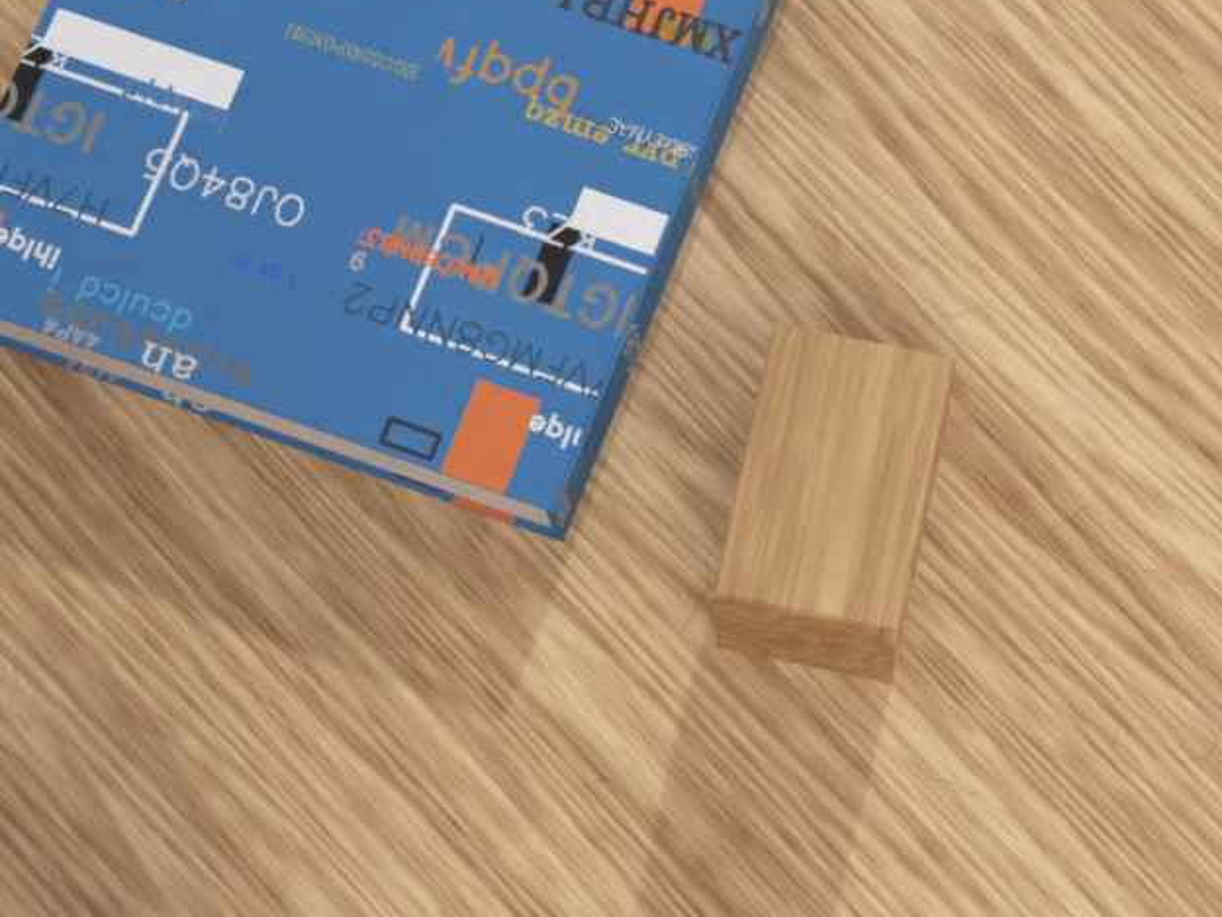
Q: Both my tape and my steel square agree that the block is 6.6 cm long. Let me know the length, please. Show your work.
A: Physical span ~ 6.6 cm (given)
There's nothing to calculate: the length is 6.6 cm.
